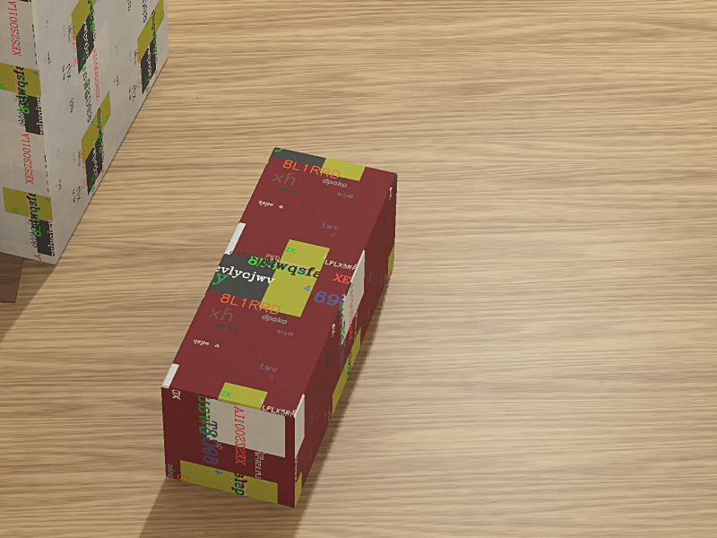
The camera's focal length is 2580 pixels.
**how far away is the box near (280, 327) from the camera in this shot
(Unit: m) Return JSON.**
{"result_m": 1.37}

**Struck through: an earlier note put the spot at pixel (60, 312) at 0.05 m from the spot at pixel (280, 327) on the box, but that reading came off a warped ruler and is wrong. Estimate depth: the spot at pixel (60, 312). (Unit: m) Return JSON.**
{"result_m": 1.47}

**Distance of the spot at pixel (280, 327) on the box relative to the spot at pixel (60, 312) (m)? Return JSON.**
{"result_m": 0.17}

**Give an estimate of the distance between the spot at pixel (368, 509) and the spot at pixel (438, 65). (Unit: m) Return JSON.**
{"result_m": 0.37}

